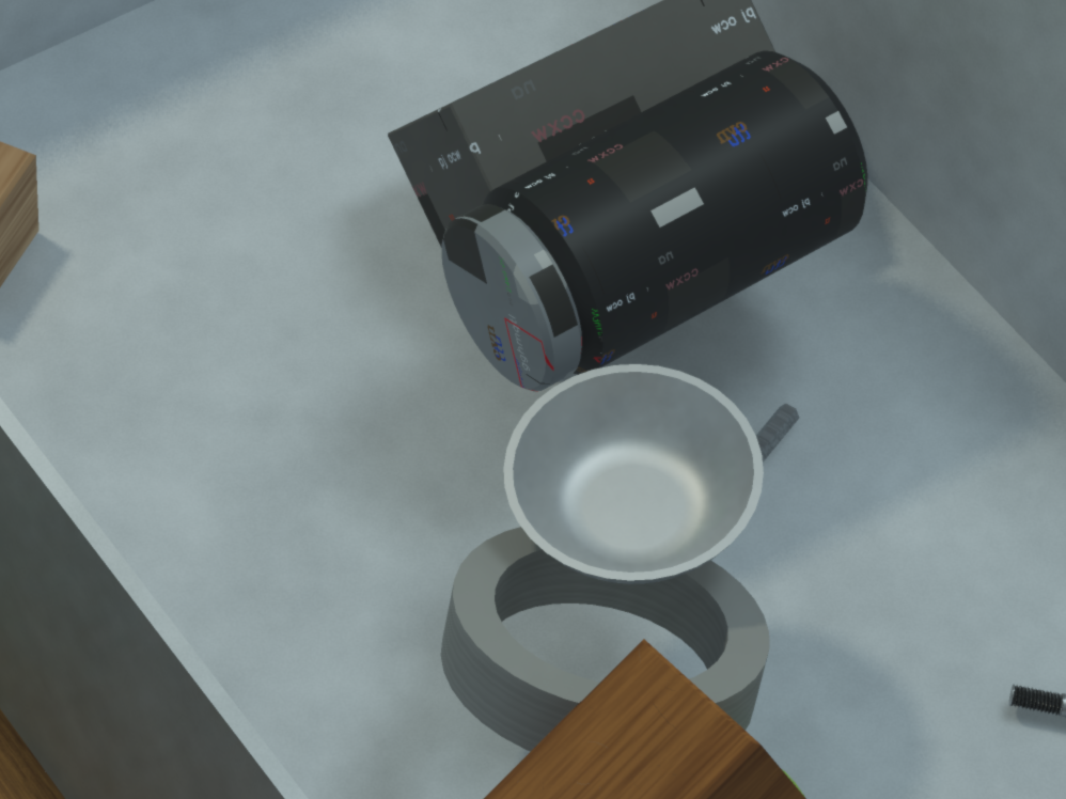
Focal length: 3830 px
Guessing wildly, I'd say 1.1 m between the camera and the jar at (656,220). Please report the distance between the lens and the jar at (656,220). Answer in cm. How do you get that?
True size: about 14.9 cm
Endpoints: (463, 322), (850, 120)
Apparent size = sqrt((850 - 463)^2 + (322 - 120)^2) = 437 px
Depth = focal length * true size / apparent size = 3830 * 14.9 / 437 = 130.6 cm
